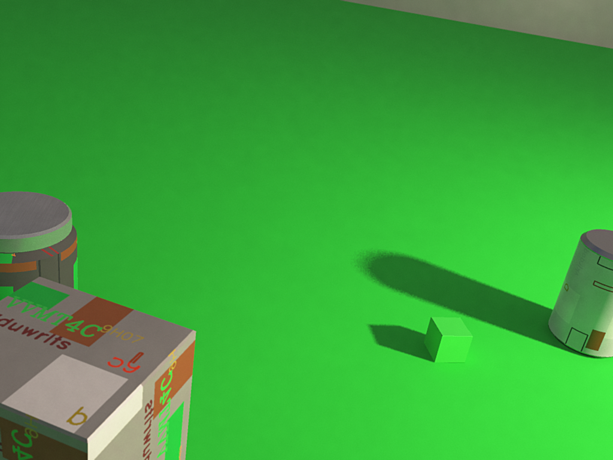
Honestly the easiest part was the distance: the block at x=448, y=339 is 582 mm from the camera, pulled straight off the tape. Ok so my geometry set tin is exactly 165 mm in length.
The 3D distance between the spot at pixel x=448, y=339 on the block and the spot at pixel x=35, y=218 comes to 373 mm.
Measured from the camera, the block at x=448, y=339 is 582 mm away.
